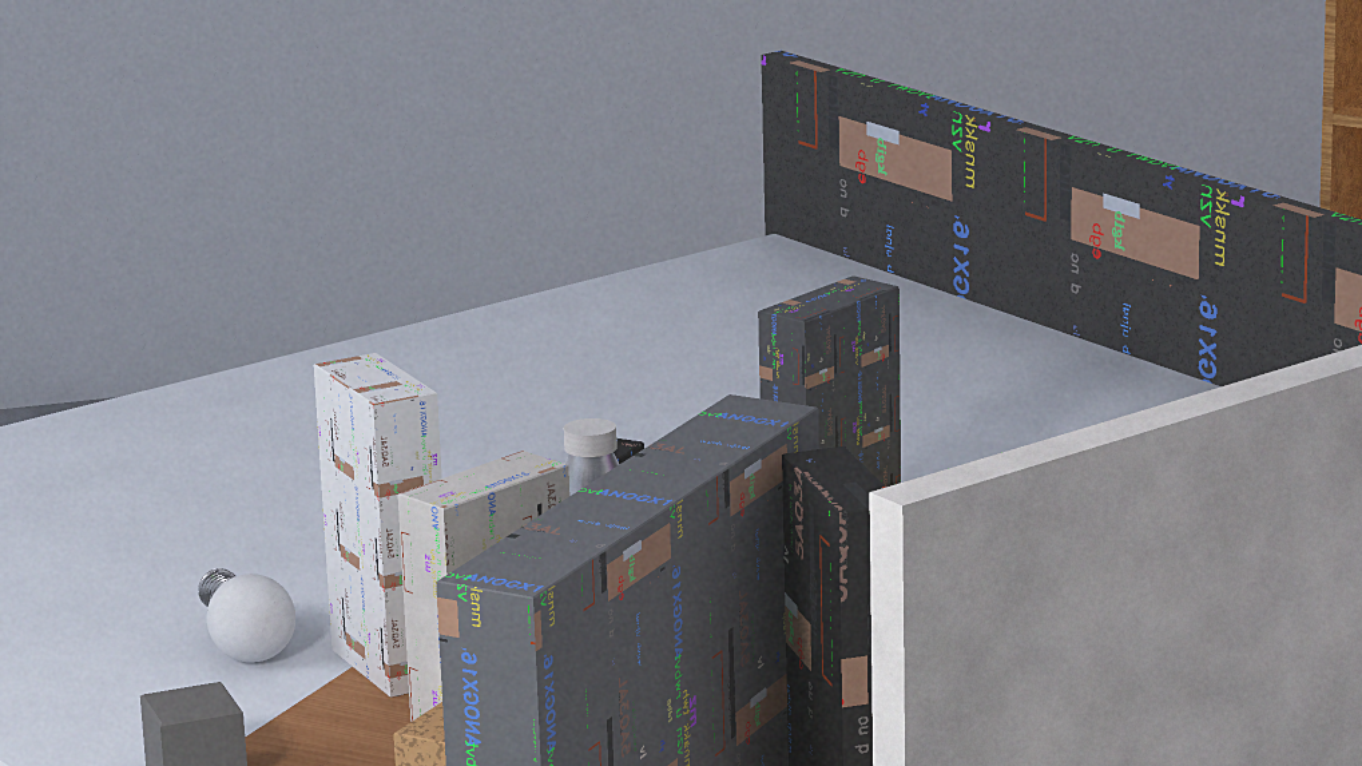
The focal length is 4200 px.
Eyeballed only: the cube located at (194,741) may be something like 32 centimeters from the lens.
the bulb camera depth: 246 centimeters
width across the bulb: 5 centimeters
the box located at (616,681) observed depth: 212 centimeters
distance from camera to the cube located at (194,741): 230 centimeters
